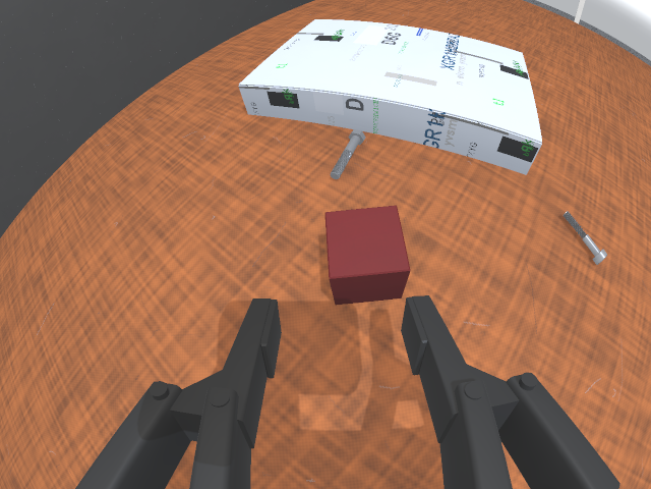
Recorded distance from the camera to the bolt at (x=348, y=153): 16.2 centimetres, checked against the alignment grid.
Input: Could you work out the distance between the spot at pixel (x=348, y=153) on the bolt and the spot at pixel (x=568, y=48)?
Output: It comes to 37.2 centimetres.
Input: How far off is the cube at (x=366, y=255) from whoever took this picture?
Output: 10.6 centimetres.
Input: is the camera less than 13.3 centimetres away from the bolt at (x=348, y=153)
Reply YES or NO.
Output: NO
